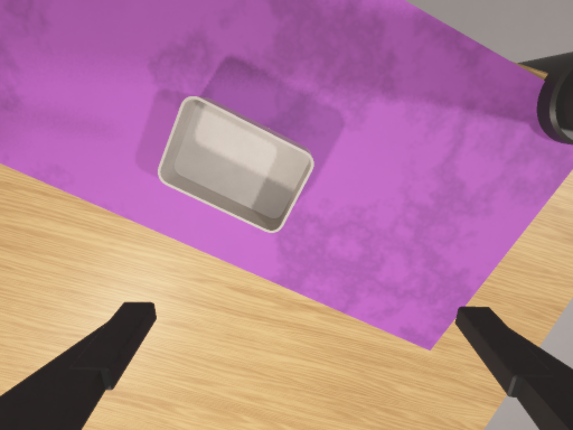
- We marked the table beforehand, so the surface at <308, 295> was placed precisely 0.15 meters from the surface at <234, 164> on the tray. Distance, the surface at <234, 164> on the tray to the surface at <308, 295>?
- 0.15 meters
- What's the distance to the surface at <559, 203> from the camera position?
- Approx. 0.29 meters
